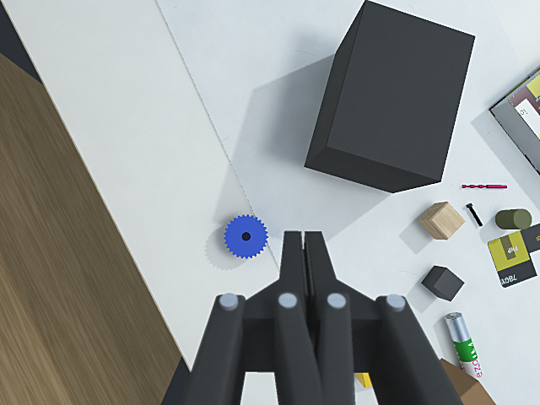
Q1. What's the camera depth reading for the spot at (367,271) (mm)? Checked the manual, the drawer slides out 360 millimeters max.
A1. 396 millimeters

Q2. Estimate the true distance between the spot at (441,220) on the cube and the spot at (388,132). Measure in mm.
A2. 131 millimeters

